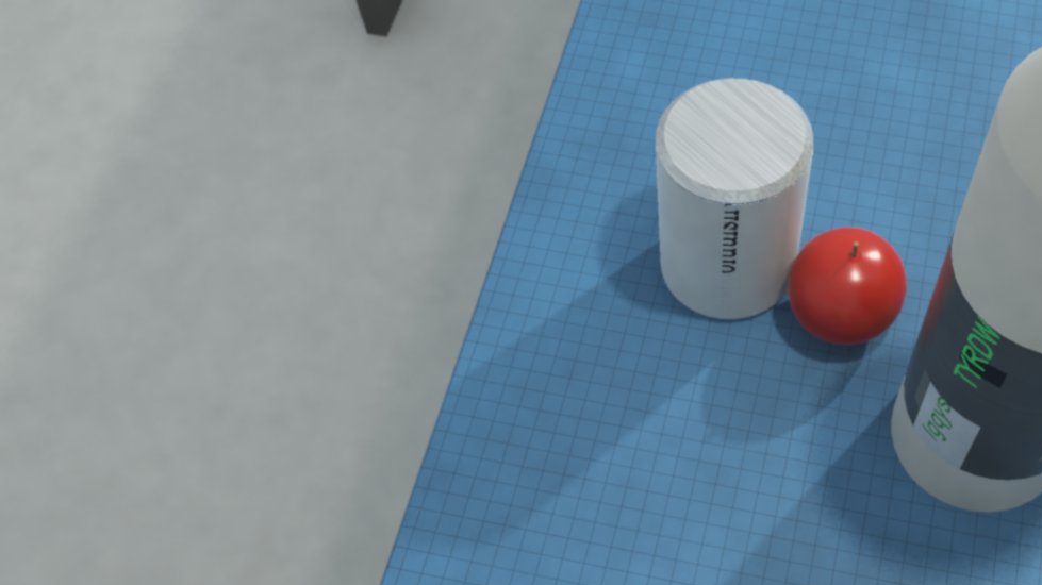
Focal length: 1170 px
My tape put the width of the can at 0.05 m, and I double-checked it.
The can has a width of 0.05 m.
